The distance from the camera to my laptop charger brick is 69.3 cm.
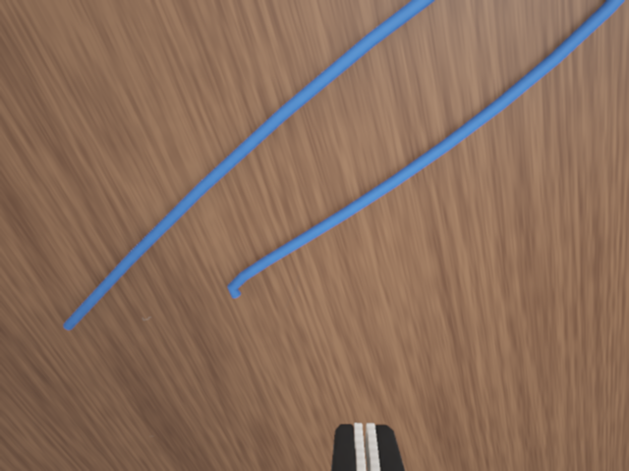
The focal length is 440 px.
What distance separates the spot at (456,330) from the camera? Approximately 21.4 cm.
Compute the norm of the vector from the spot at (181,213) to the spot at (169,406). Approximately 12.1 cm.
